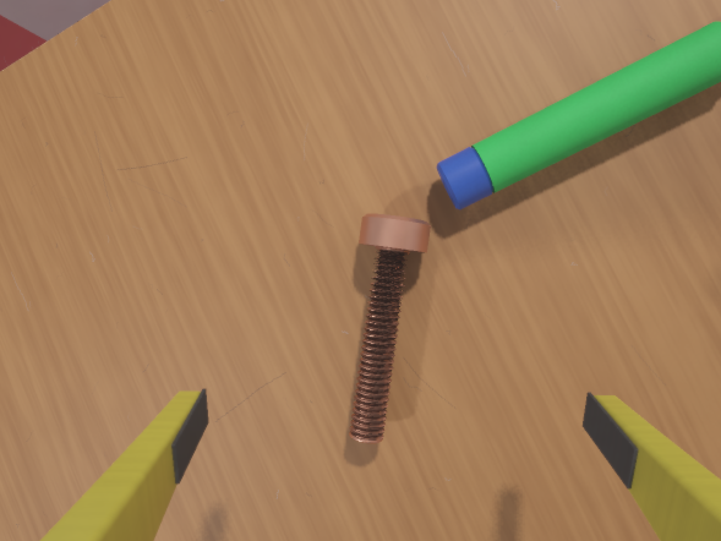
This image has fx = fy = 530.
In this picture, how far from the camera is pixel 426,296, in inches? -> 7.2 in.
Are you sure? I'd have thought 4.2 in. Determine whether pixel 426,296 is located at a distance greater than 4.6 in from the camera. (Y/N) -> Y.
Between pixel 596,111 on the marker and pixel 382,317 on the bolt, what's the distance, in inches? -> 3.5 in.
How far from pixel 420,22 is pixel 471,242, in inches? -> 3.1 in.
